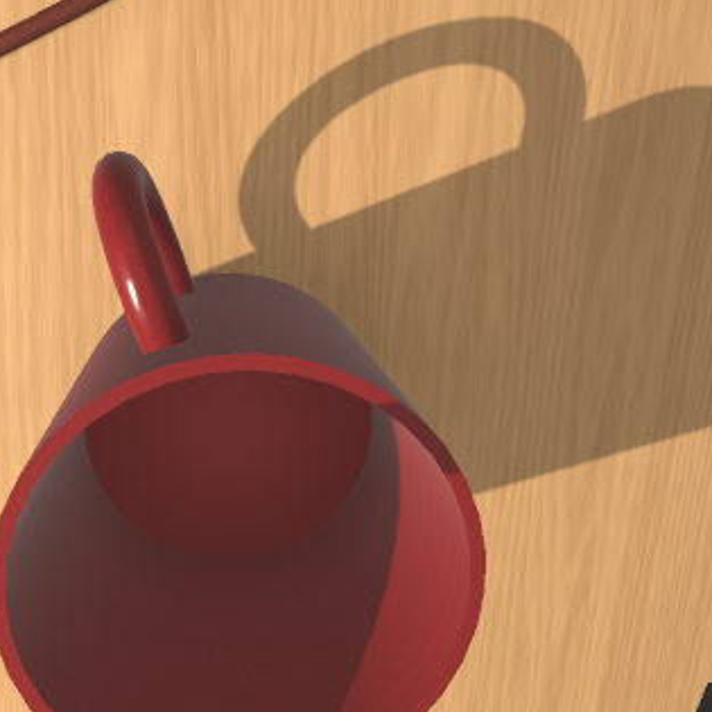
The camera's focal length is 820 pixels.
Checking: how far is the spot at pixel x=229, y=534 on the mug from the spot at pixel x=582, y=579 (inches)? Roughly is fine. 5 inches
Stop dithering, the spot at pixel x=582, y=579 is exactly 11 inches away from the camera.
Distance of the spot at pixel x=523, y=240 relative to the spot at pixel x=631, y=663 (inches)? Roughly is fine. 6 inches
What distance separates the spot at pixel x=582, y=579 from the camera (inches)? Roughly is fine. 11 inches
